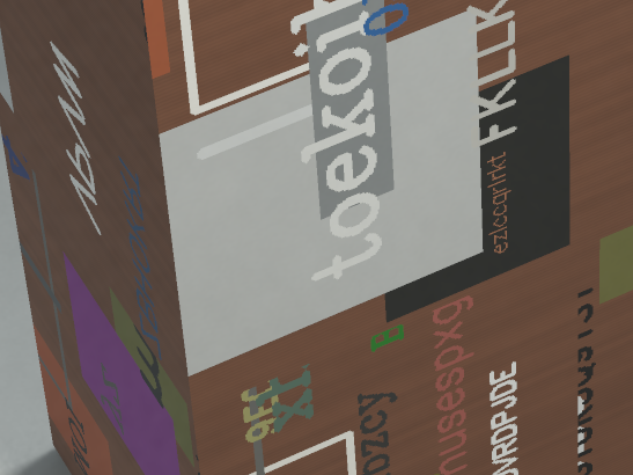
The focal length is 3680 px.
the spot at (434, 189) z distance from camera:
41.3 cm
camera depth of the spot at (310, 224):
40.7 cm
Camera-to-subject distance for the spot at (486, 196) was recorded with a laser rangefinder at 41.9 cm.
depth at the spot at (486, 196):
41.9 cm
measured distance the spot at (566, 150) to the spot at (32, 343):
11.8 cm
